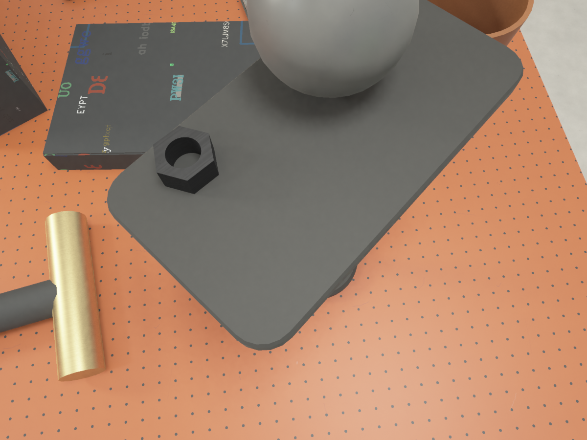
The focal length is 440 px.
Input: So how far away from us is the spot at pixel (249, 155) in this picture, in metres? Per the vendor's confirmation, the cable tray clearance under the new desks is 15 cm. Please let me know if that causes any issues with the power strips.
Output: 0.158 metres
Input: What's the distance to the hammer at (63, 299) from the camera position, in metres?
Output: 0.277 metres
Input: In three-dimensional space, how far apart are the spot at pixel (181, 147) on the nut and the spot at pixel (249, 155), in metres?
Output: 0.024 metres
